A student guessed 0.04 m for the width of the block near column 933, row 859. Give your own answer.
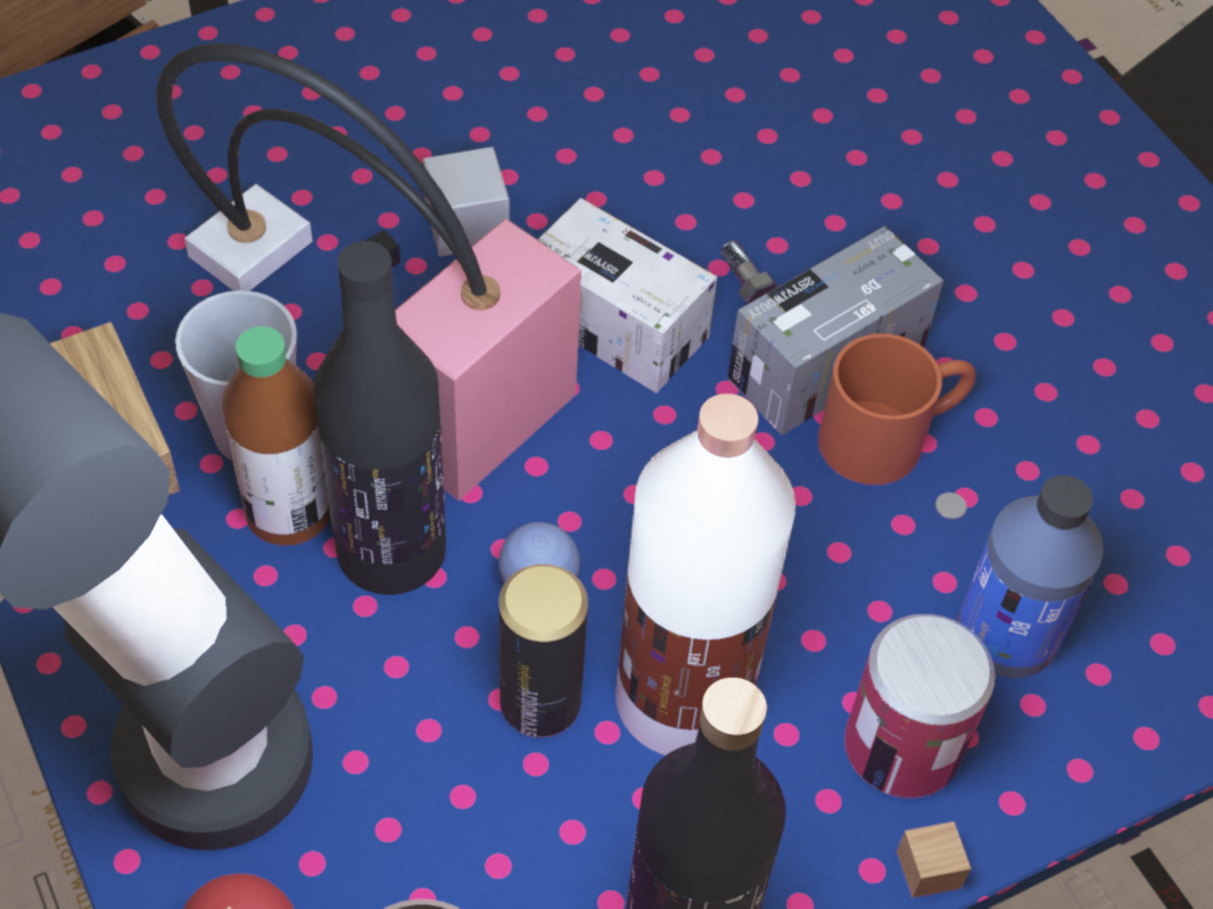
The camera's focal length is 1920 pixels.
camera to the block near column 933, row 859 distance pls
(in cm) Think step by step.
Actual span ~ 3.8 cm
Endpoints: (902, 865), (964, 853)
Apparent span = sqrt((964 - 902)**2 + (865 - 853)**2) = 63 px
Distance from the camera = focal length * actual span / apparent span = 1920 * 3.8 / 63 = 115.8 cm
